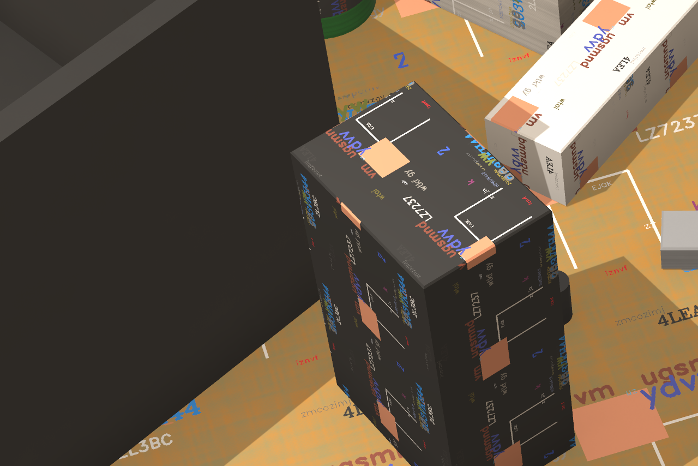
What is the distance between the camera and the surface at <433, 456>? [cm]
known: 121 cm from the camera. 121
